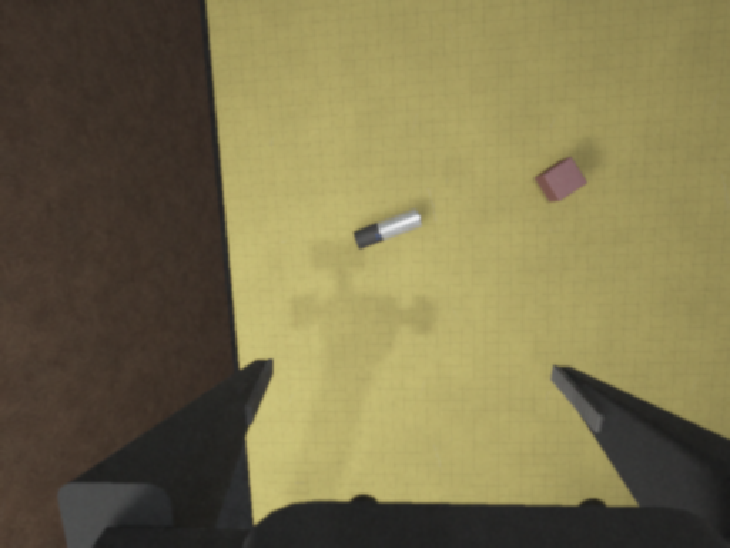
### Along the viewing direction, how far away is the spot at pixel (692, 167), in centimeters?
41.3 cm

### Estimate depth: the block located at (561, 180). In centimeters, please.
39.6 cm

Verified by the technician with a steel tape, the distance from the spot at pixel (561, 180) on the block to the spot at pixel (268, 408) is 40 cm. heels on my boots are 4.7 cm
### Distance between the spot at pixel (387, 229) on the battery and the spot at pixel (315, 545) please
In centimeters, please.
38.5 cm

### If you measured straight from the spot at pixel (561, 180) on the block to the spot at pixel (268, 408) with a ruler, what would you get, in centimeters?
40 cm

